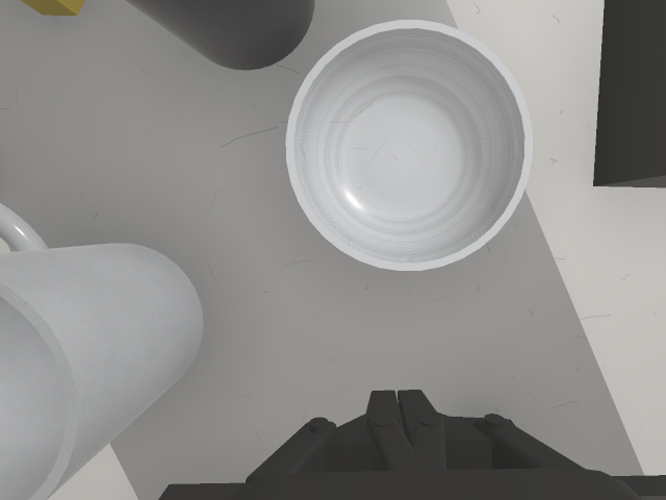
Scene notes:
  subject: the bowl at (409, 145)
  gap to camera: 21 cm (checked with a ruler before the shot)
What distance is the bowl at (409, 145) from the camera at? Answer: 21 cm.
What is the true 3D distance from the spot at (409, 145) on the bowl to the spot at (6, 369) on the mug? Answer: 22 cm.
